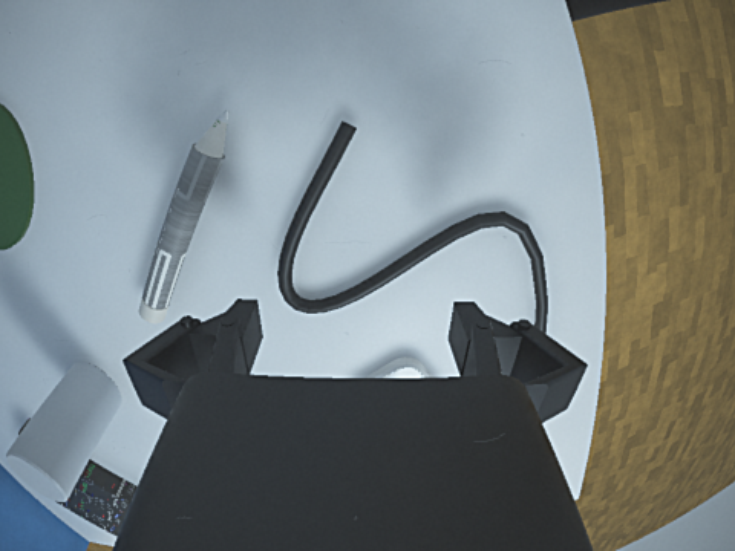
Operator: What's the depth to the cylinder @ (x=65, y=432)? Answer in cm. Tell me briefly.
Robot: Somewhere near 15.1 centimetres.
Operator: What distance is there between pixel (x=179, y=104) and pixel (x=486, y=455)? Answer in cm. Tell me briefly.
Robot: About 16.4 centimetres.
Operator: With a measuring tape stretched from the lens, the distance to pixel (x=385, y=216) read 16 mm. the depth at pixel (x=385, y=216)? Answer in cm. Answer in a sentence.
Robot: About 16.2 centimetres, going by the photo. Is 16 mm a typo?
